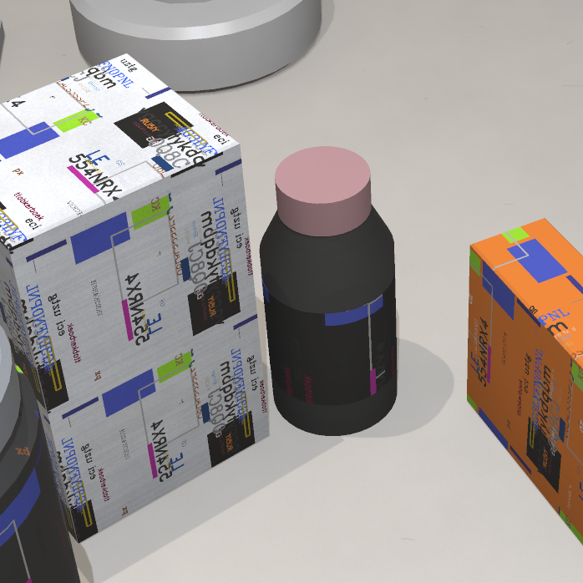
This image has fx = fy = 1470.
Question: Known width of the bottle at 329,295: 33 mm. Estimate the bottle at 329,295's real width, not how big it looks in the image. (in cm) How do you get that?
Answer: Real size ≈ 3.3 cm (your figure)
Answer: 3.3 cm
